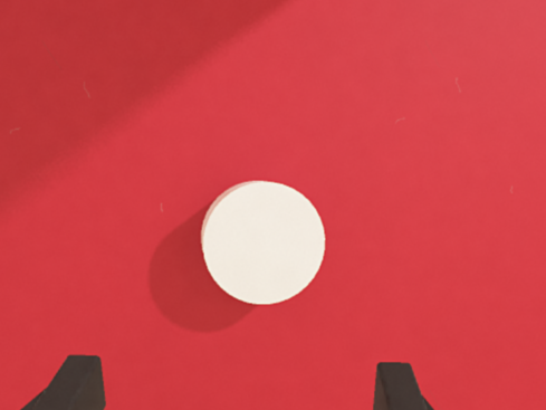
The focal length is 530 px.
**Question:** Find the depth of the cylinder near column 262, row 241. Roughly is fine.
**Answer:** 20 centimeters.

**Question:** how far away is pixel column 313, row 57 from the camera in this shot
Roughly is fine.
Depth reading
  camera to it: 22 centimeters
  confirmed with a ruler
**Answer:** 22 centimeters.

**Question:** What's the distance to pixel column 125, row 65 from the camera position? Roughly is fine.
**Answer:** 21 centimeters.

